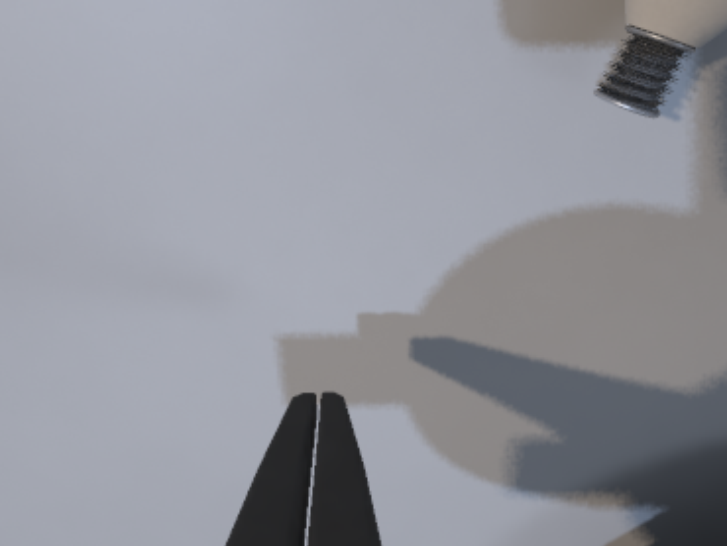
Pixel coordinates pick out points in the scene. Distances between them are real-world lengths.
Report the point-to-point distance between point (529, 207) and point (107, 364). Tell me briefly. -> approx 10.8 cm
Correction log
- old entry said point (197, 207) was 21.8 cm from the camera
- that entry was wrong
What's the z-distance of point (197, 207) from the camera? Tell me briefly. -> Looks like 11.8 cm.
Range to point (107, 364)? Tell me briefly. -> Depth: 14.1 cm.
